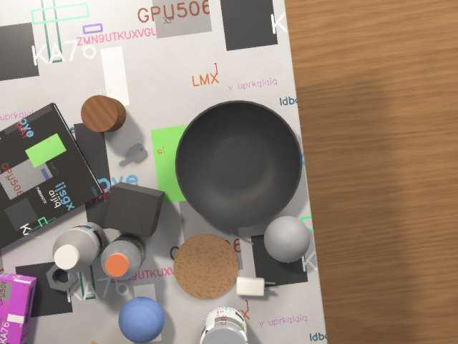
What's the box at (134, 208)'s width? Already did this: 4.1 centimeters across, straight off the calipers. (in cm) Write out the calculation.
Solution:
Real size ≈ 4.1 cm, as given
So the width is 4.1 cm.
